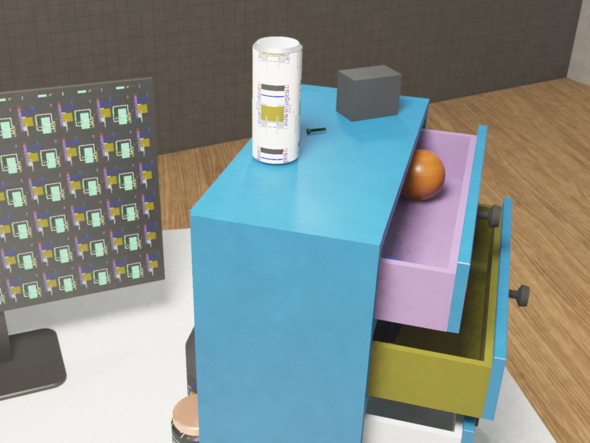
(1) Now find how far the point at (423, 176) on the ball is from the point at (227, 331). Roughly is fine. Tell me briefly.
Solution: approx 34 centimetres
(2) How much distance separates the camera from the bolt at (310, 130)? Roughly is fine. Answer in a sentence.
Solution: It's roughly 94 centimetres from the lens.
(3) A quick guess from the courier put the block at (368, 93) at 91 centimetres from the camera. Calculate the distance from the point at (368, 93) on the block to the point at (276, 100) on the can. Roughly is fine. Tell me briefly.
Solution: Close to 20 centimetres.
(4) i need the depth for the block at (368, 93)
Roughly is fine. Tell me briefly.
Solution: Close to 97 centimetres.
